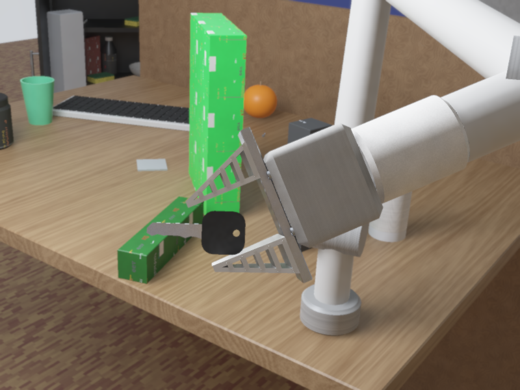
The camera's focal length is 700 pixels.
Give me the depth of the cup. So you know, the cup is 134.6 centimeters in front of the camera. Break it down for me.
Depth ≈ 134.6 cm, as given
There's nothing to calculate: the depth is 134.6 cm.
